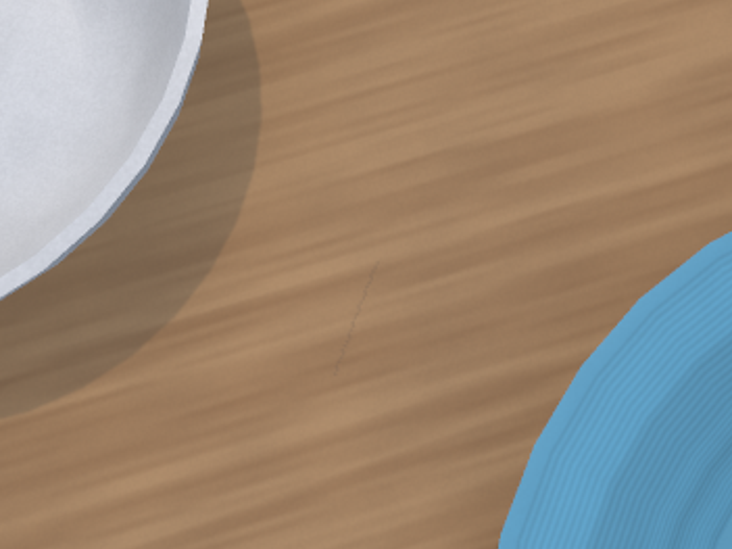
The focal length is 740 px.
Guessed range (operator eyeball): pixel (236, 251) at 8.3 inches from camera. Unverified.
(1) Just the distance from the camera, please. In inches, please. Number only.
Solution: 6.7
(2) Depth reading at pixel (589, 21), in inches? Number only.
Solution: 6.6
